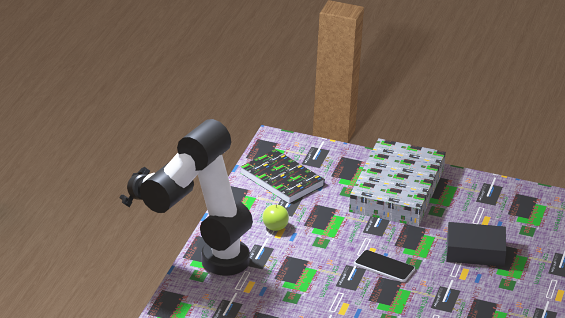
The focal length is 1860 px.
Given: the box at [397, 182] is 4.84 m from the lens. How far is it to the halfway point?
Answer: That would be 2.42 m.
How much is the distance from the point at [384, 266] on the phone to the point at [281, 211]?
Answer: I get 0.3 m.
